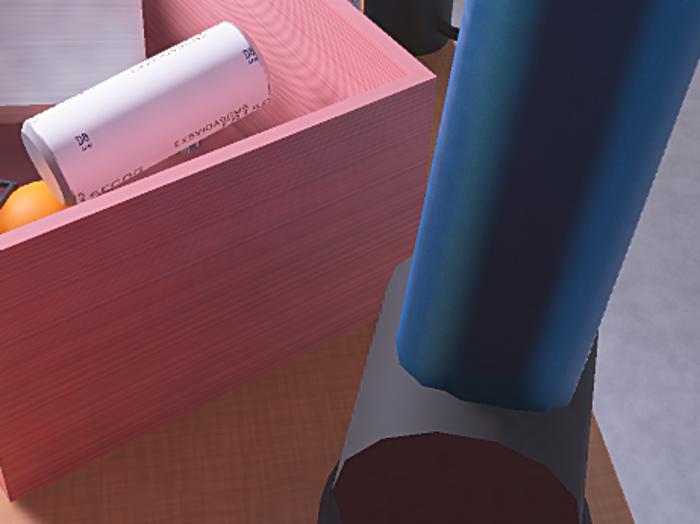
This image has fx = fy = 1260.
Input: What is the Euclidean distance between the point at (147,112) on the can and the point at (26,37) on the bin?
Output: 4 inches
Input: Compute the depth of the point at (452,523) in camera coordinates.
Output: 20.8 inches
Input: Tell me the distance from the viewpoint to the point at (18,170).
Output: 33.1 inches
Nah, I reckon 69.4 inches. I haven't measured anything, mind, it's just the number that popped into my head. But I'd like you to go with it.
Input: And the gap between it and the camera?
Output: 33.1 inches
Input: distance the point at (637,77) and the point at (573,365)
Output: 5.9 inches
